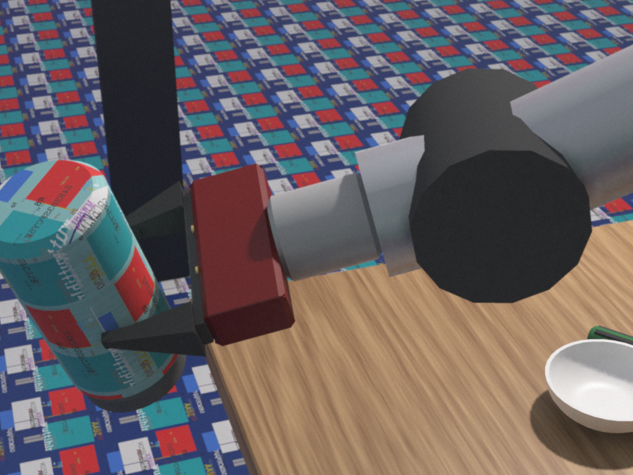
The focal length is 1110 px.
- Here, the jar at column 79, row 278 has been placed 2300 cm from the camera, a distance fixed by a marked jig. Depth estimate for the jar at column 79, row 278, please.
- That 2300 cm doesn't fit this picture. I'd estimate 59.7 cm.
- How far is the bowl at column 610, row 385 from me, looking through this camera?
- 91.9 cm
